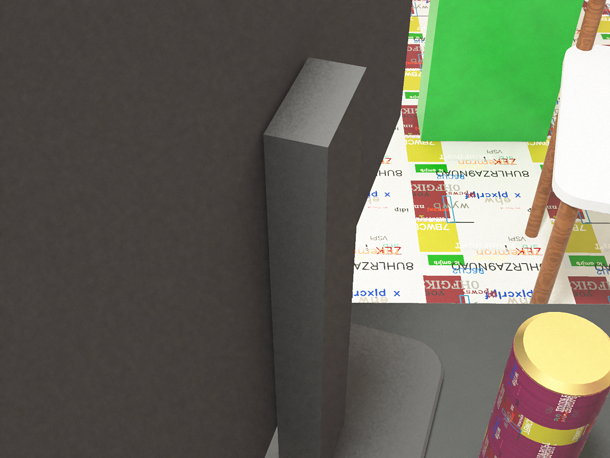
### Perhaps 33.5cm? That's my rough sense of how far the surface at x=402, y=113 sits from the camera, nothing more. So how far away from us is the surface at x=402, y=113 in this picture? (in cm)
200.9

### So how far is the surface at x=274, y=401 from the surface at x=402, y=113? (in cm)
165.8

